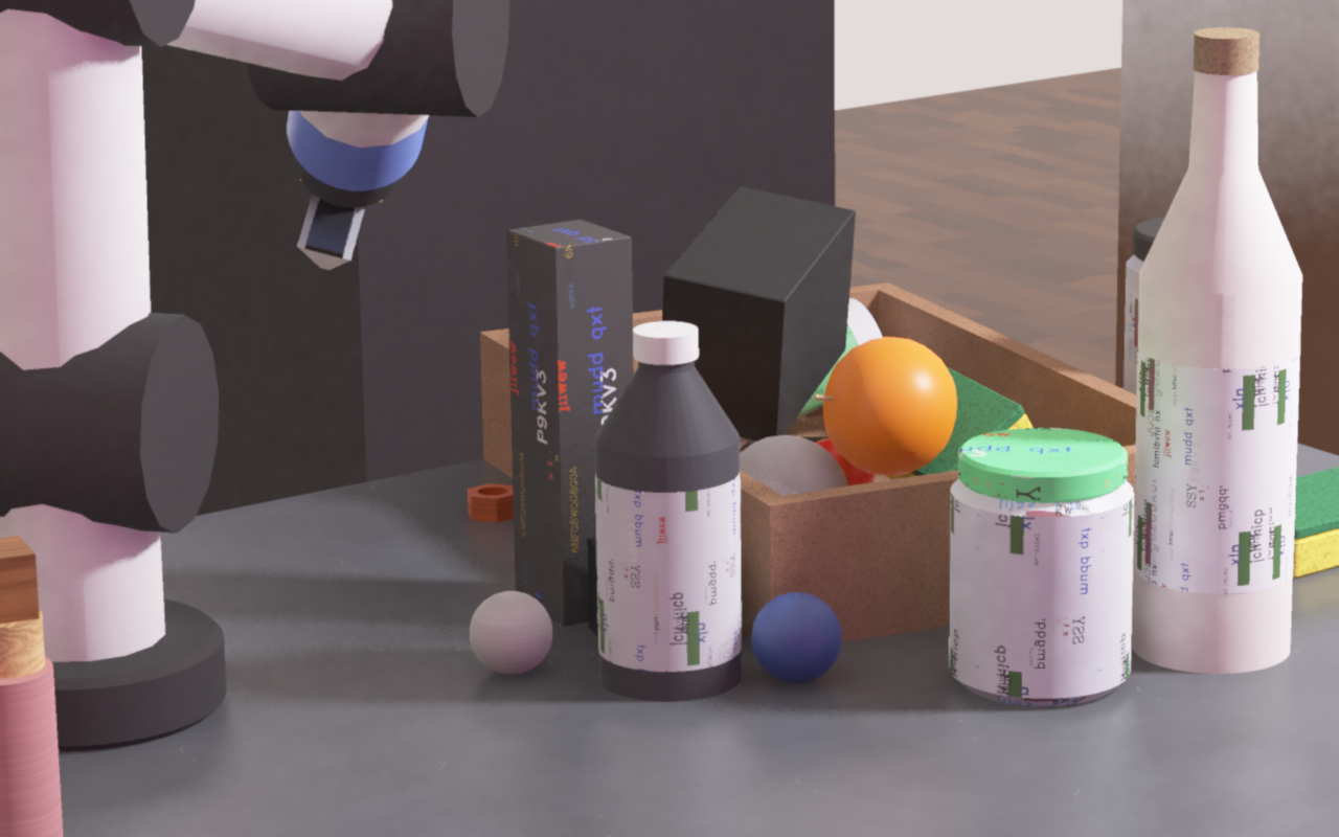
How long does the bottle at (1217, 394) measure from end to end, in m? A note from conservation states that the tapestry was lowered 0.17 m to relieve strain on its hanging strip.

~0.31 m

